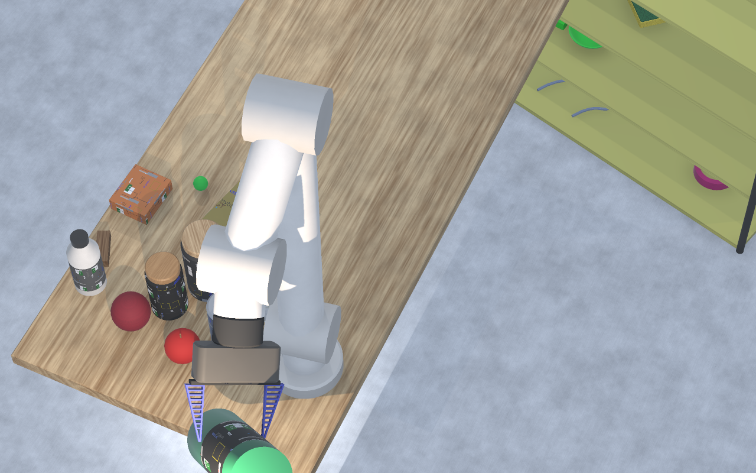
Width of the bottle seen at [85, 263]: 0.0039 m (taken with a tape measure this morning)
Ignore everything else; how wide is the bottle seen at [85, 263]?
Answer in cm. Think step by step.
0.0039 m can't be right, so I'll go by the picture.
Distance from the camera ≈ 316.6 cm
Edge pixels: (70, 266), (101, 258)
Size in pixels = √((101 − 70)² + (266 − 258)²) = 32 px
Focal length ≈ 1910 px
Physical size = distance from the camera × size in pixels ÷ focal length = 316.6 × 32 ÷ 1910 = 5.3 cm
